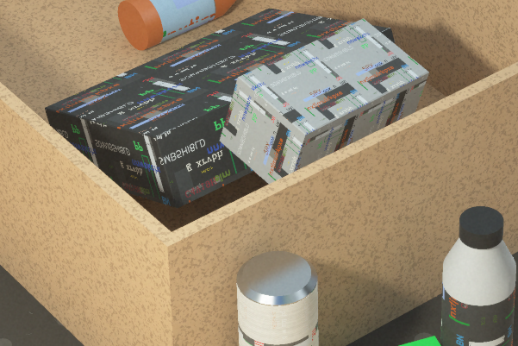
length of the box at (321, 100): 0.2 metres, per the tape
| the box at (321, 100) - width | 0.11 metres |
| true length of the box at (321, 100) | 0.2 metres |
